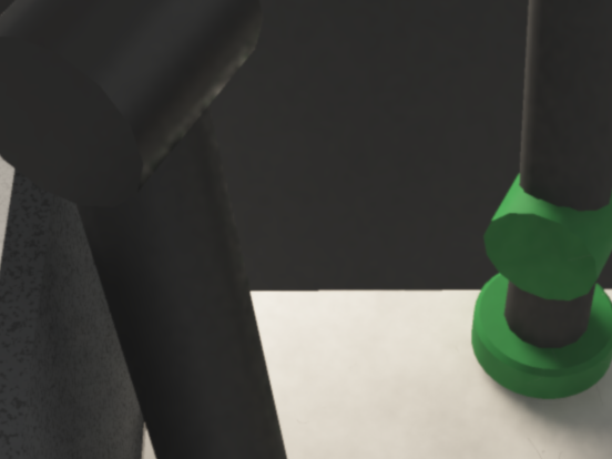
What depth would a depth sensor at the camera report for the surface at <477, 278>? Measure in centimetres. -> 175.2
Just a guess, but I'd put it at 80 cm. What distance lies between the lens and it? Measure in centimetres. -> 175.2
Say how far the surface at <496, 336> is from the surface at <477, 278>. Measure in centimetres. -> 54.8
